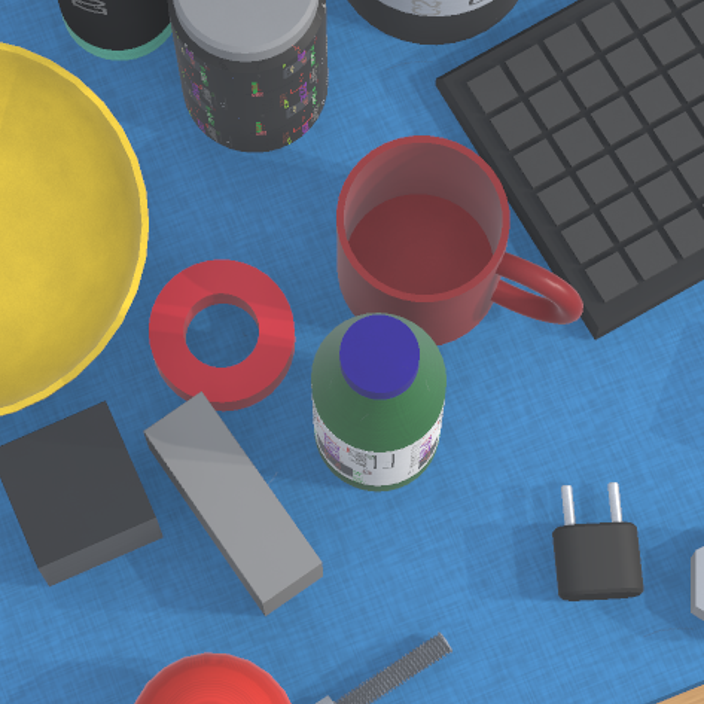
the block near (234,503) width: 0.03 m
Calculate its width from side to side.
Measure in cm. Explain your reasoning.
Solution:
Physical size = 3.0 cm (given)
So the width is 3.0 cm.
